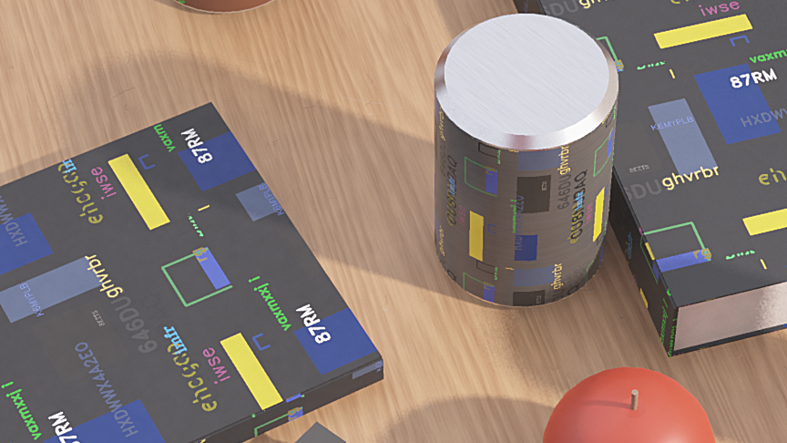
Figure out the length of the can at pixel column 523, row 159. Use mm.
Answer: 126 millimetres
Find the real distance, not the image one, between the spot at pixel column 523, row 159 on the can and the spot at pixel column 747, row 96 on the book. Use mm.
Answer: 153 millimetres
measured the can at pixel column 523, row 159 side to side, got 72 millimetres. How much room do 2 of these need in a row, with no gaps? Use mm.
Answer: 144 millimetres
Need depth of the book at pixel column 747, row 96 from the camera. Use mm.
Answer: 1092 millimetres
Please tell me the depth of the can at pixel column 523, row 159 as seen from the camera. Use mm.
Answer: 982 millimetres
